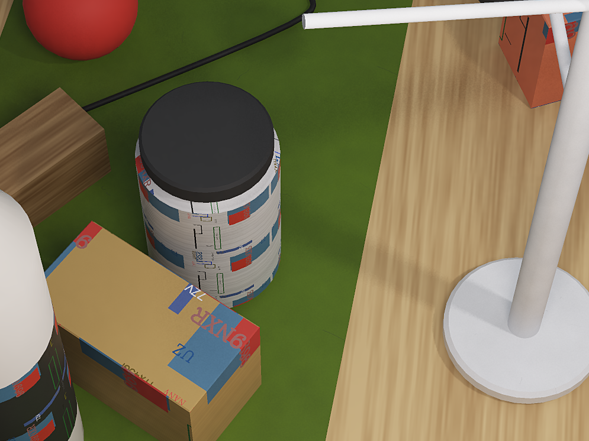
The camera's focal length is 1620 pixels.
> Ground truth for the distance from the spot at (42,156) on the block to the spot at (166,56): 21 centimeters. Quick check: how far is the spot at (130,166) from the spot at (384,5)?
32.2 centimeters
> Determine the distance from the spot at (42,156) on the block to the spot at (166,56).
21 centimeters, going by the figure you gave.
